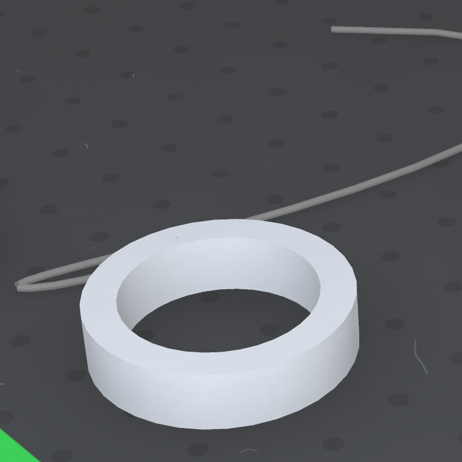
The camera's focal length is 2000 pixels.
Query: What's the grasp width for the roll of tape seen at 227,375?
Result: 100 mm.
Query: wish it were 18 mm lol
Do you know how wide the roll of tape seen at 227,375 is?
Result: 100 mm.
